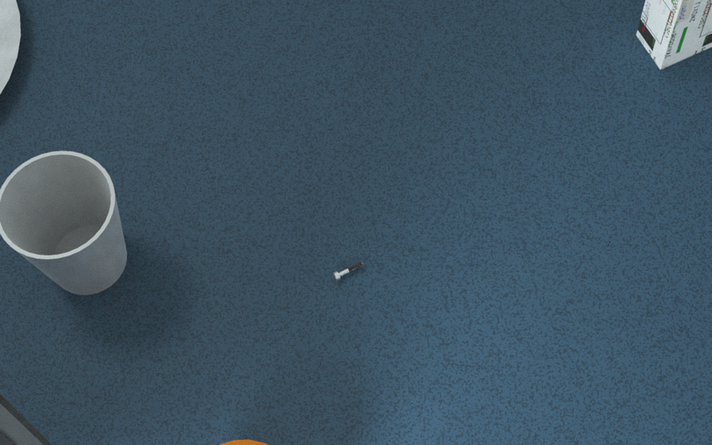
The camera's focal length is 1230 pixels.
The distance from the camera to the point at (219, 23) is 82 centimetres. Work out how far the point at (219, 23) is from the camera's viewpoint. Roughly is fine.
82 centimetres
